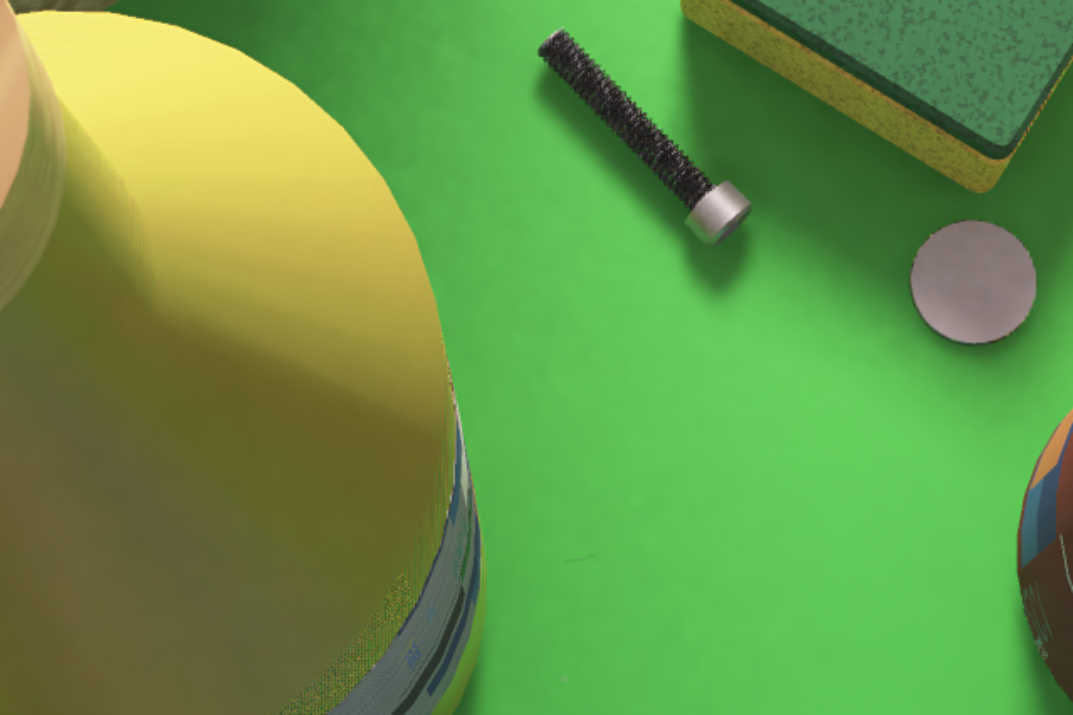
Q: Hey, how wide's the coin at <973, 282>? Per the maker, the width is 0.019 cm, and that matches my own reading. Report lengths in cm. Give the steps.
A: 0.019 cm can't be right, so I'll go by the picture.
Distance ≈ 52.7 cm
Edge pixels: (918, 255), (1030, 311)
Size in the image = sqrt((1030 - 918)^2 + (311 - 255)^2) = 125 px
Focal length ≈ 3480 px
True size = distance * size in the image / focal length = 52.7 * 125 / 3480 = 1.9 cm
